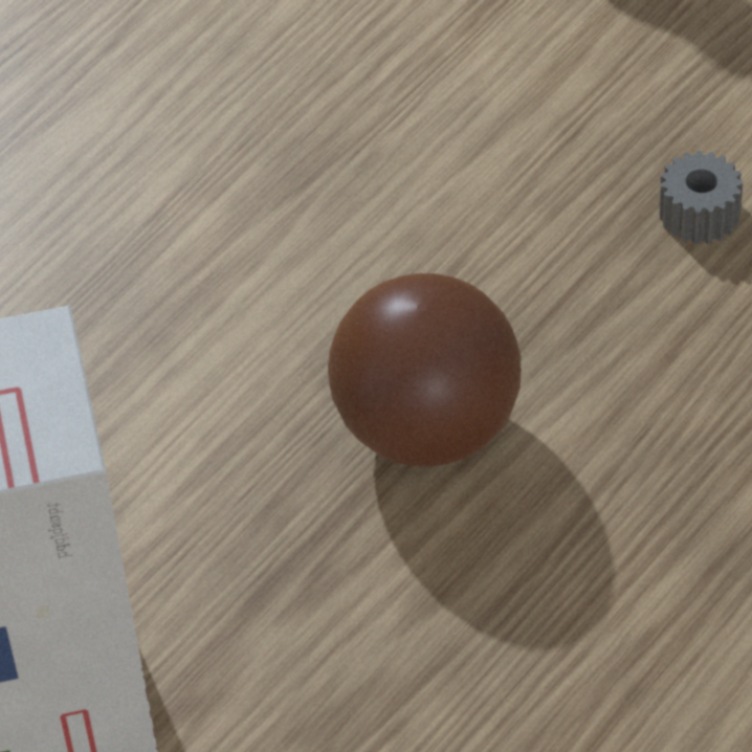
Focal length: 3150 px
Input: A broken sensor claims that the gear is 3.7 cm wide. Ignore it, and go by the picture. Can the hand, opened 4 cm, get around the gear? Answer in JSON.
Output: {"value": true}
